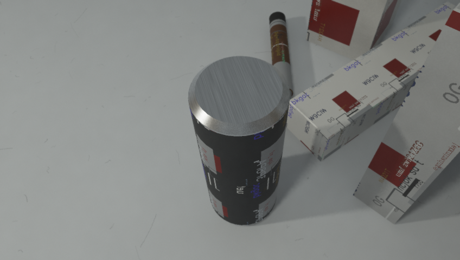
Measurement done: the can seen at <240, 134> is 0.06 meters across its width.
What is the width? 0.06 meters.
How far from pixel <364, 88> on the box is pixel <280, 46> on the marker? ~0.12 meters.
